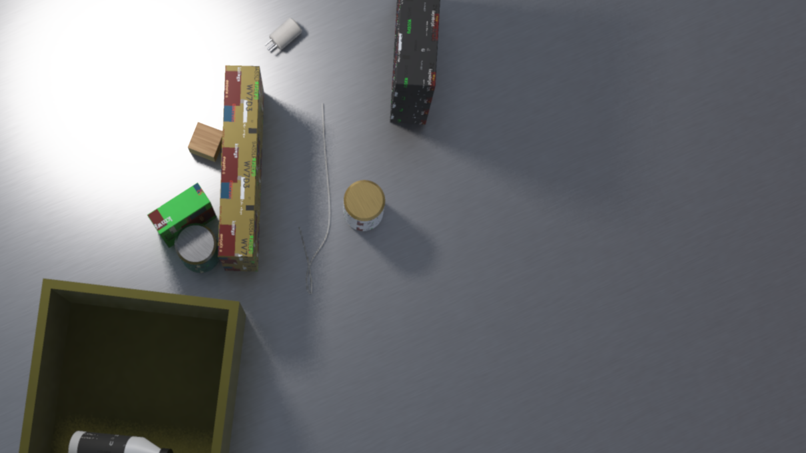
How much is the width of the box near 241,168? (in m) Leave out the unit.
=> 0.06
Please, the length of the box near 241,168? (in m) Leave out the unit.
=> 0.33
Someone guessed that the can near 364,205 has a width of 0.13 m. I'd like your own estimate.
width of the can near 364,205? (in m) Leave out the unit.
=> 0.07
